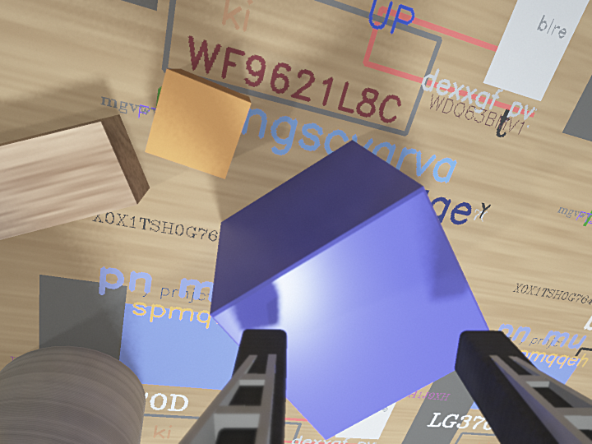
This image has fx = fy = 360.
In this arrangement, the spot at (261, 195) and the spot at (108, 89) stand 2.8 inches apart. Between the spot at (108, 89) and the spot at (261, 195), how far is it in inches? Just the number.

2.8

